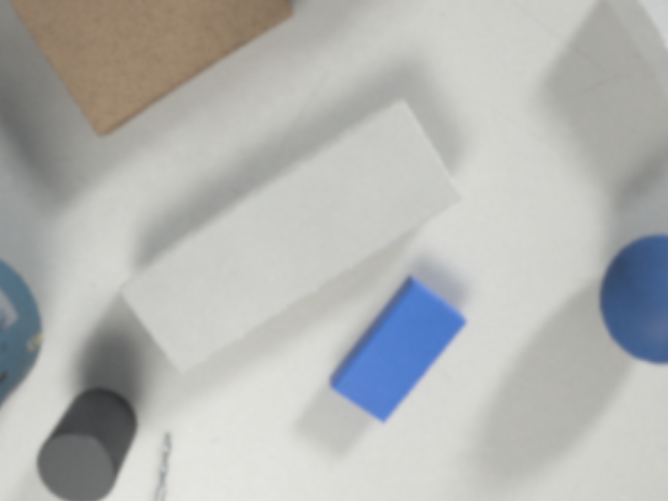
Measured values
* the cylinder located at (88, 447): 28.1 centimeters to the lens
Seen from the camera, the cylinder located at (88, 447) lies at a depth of 28.1 centimeters.
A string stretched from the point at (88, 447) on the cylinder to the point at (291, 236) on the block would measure 11.9 centimeters.
